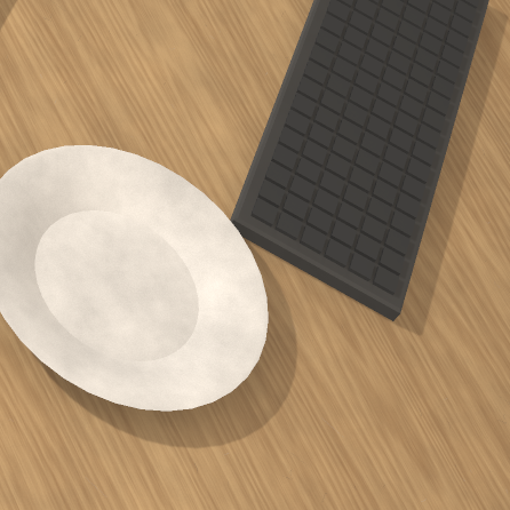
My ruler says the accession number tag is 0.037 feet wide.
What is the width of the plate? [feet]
0.7 feet.

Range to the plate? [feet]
4.6 feet.

